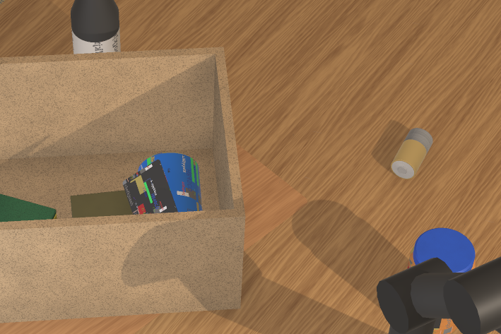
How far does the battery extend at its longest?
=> about 7 centimeters
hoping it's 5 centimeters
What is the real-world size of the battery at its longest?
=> about 7 centimeters
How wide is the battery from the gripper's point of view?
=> about 3 centimeters
